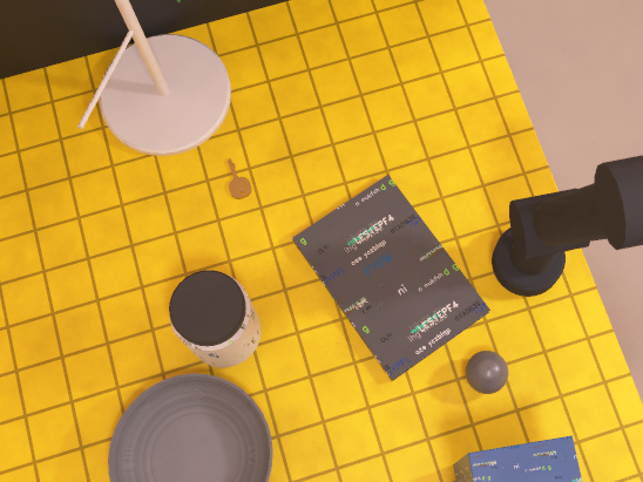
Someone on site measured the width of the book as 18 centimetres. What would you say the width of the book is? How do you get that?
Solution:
Real size ≈ 18.0 cm (from the question)
There's nothing to calculate: the width is 18.0 cm.
